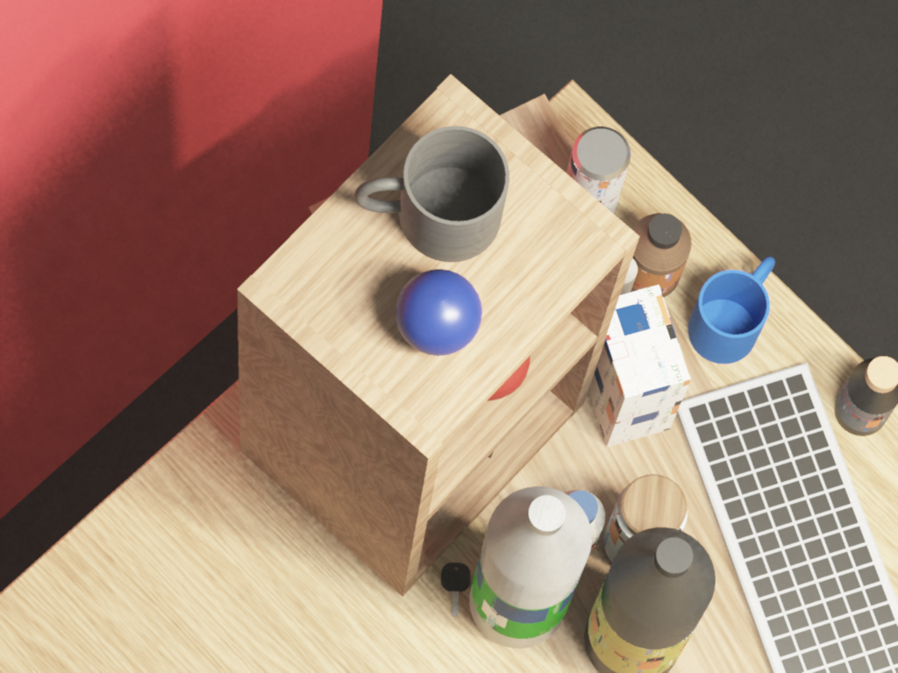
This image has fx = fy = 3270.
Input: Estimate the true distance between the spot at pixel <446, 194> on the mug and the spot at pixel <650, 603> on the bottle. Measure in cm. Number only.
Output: 39
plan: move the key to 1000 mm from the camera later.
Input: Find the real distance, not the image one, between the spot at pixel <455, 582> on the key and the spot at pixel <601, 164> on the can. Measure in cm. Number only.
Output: 40
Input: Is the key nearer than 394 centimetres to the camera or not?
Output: yes
